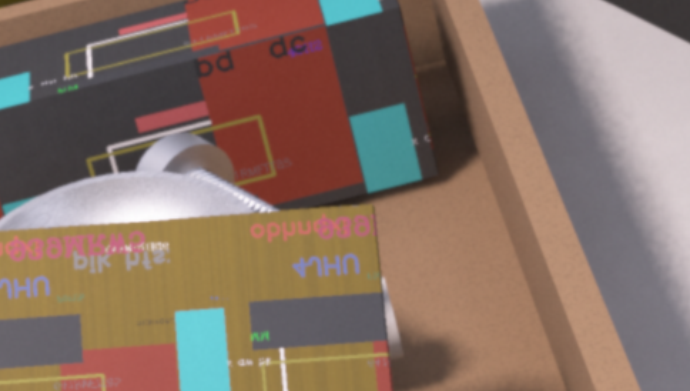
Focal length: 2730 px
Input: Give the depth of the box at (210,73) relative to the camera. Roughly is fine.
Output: Roughly 1.09 meters
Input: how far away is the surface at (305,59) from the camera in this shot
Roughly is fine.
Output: Roughly 1.1 meters
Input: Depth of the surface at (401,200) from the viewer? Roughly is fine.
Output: Roughly 1.12 meters
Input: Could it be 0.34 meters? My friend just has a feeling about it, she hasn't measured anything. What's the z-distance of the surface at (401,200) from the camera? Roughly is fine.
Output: Roughly 1.12 meters
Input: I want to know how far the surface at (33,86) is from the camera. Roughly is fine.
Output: Roughly 1.1 meters
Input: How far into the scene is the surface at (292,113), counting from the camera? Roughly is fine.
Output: Roughly 1.11 meters
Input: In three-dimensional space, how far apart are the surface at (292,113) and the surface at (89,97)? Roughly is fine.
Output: Roughly 0.08 meters
